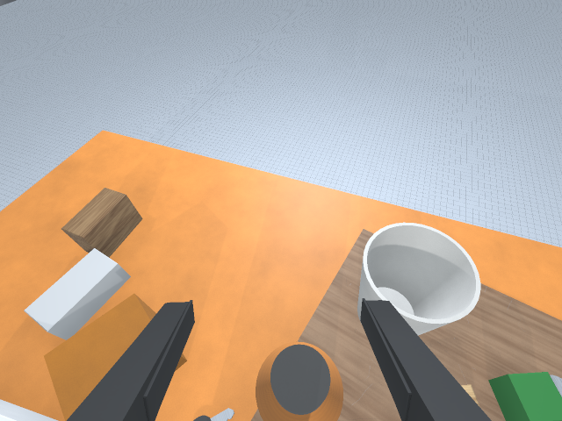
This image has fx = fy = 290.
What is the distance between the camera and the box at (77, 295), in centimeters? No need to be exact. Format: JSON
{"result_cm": 29}
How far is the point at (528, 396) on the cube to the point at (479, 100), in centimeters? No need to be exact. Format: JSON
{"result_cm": 205}
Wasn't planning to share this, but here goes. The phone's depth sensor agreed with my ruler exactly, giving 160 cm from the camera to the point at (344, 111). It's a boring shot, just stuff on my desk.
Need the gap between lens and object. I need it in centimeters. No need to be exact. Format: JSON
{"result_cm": 160}
